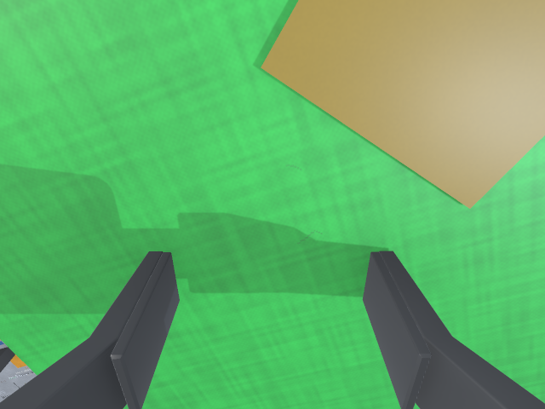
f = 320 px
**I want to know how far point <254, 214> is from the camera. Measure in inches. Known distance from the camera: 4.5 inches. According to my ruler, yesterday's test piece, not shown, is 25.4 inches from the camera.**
4.5 inches.

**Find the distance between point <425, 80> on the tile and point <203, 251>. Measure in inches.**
3.7 inches.

